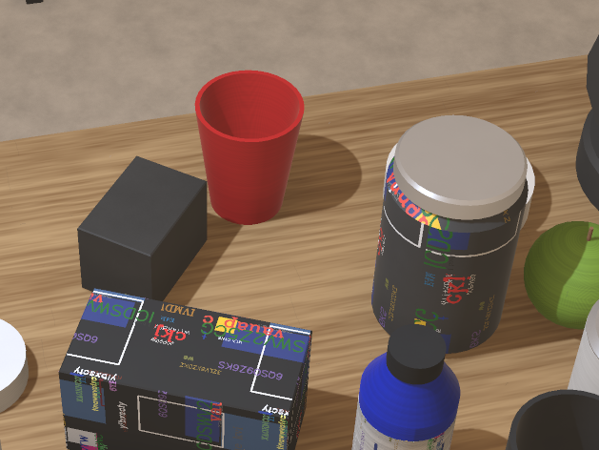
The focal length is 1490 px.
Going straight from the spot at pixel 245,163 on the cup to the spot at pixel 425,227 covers 6 inches.
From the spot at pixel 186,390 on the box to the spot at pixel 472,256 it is 7 inches.
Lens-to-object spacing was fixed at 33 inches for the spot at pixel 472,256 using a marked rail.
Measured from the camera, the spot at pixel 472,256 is 33 inches away.
